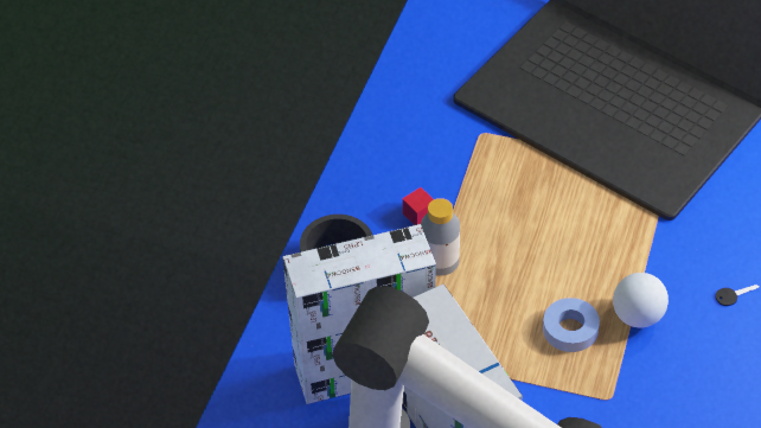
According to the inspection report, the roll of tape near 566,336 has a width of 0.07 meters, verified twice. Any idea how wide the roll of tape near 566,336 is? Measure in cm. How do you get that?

Actual size = 7.0 cm (from the question)
So the width is 7.0 cm.
